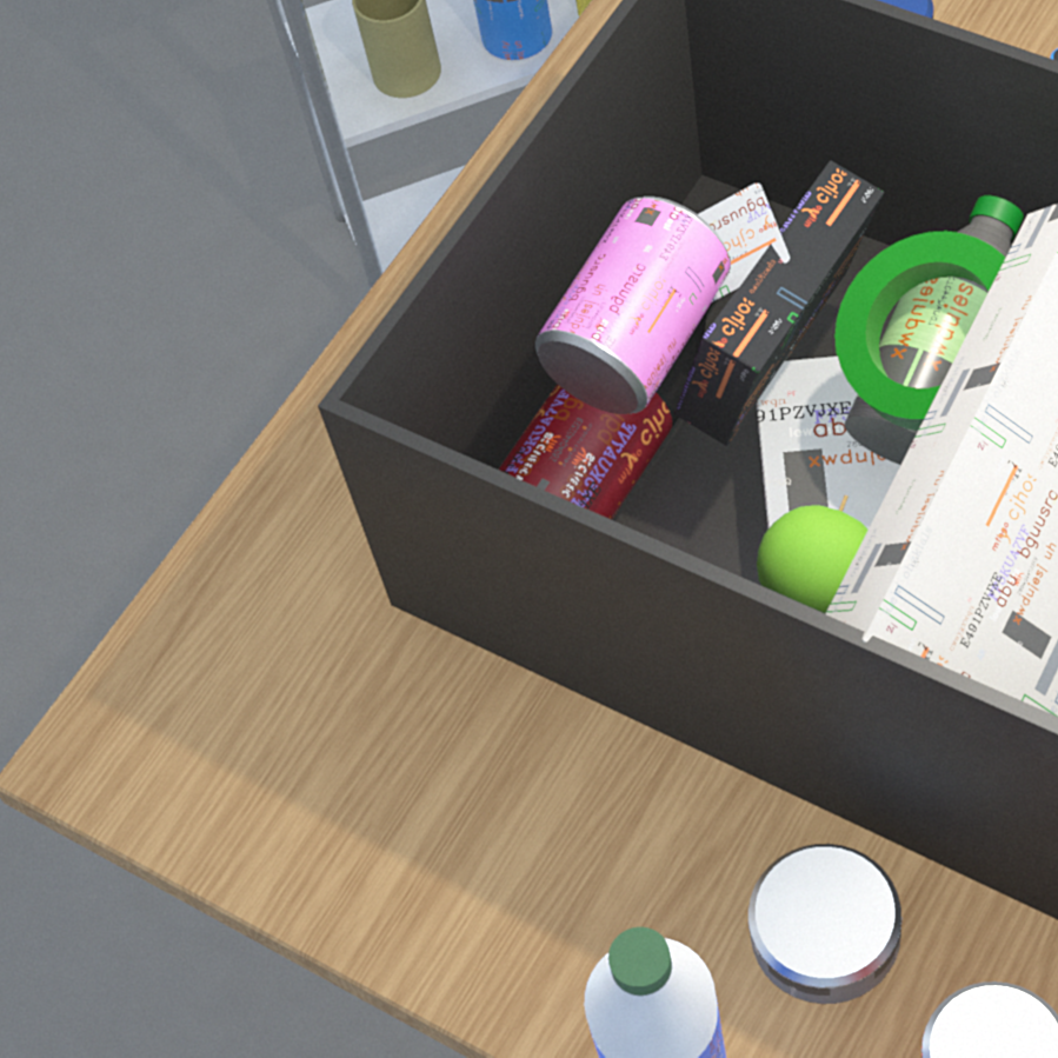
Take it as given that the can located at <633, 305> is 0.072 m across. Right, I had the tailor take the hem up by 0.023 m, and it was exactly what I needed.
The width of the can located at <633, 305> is 0.072 m.
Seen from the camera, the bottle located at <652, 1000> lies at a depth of 1.077 m.
